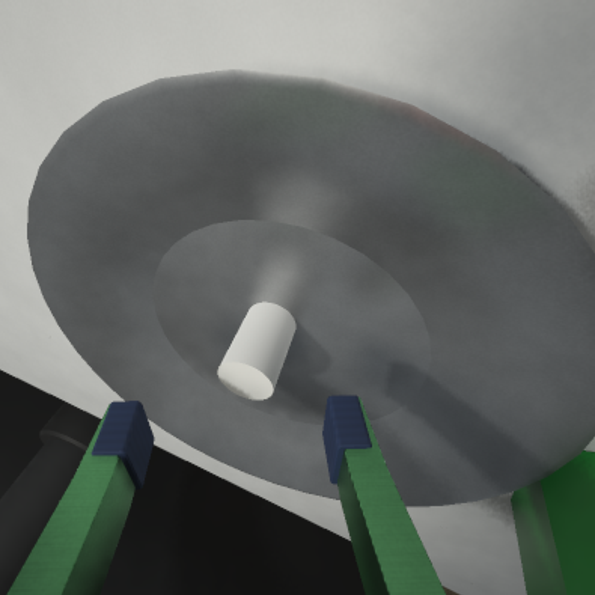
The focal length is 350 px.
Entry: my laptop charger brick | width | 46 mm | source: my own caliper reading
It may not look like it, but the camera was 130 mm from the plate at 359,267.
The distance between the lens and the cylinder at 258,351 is 133 mm.
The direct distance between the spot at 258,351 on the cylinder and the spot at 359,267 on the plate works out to 49 mm.
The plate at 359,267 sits 130 mm from the camera.
